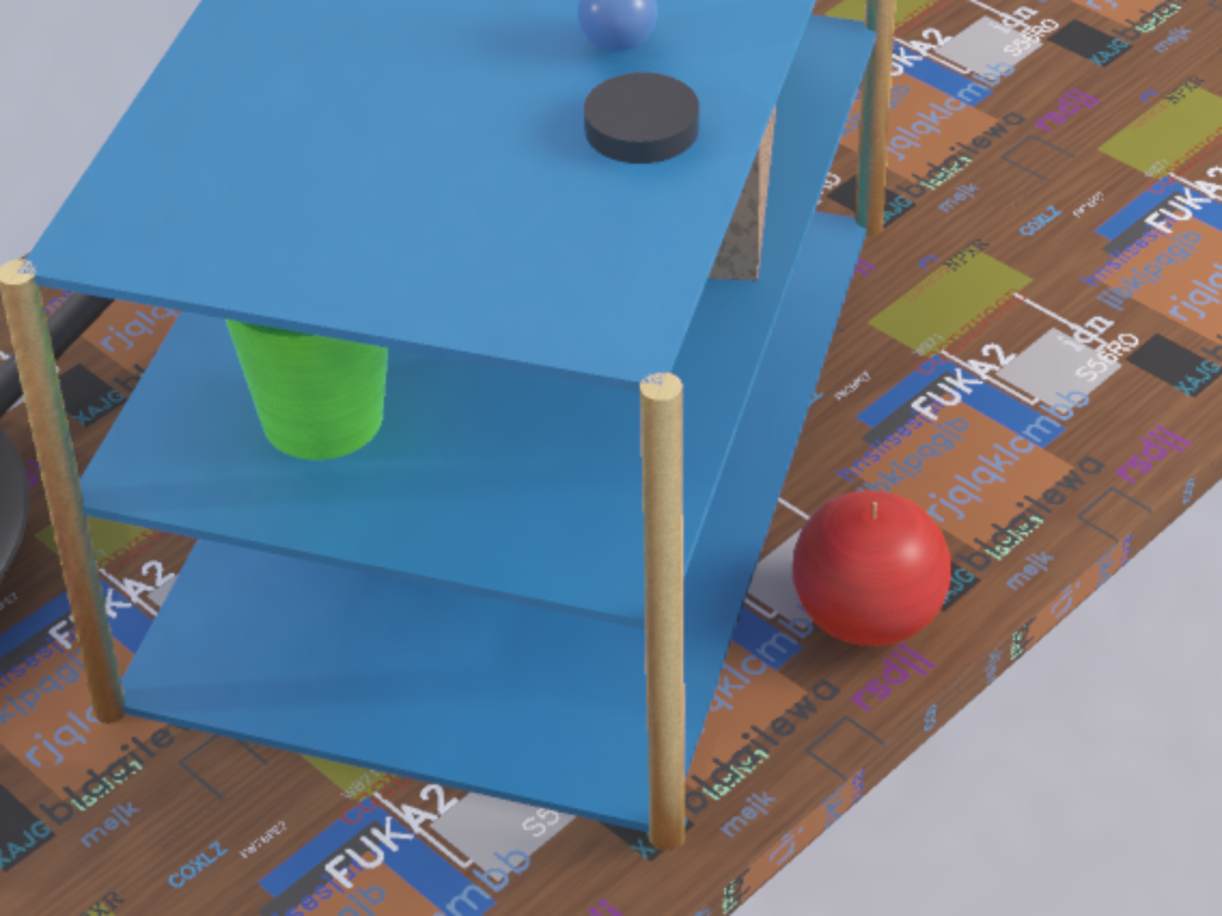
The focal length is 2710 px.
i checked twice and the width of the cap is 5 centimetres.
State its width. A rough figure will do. 5 centimetres wide.
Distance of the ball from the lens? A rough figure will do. That's 123 centimetres.
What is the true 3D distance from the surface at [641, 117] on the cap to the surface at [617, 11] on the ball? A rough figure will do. It comes to 6 centimetres.
